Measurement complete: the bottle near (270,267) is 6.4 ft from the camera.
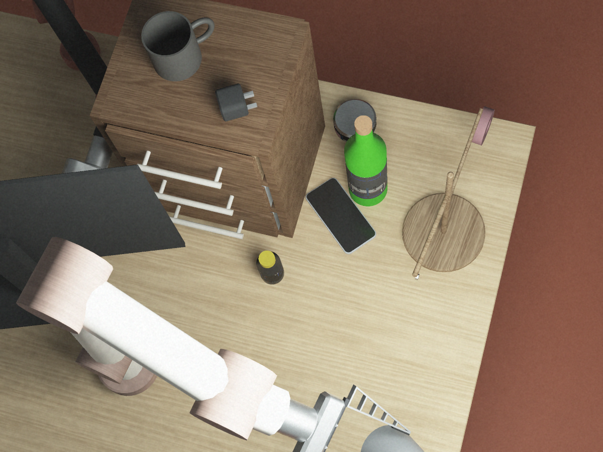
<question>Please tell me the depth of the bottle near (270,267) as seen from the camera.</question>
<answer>6.4 ft.</answer>
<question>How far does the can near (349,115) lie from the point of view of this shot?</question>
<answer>6.9 ft from the camera.</answer>
